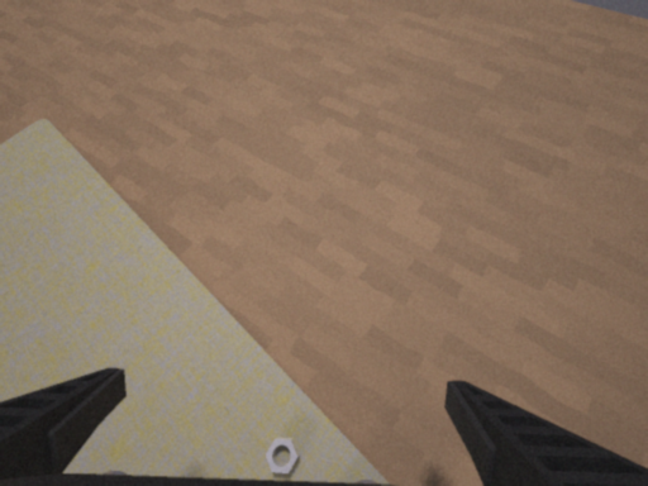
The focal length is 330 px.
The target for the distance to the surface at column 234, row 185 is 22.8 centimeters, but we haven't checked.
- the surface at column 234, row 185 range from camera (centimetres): 22.4
